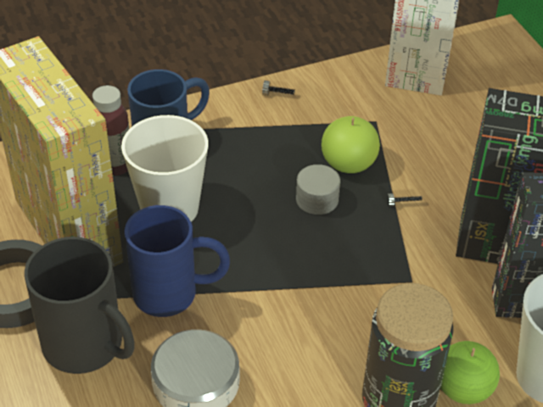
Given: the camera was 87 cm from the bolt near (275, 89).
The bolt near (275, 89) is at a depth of 87 cm.
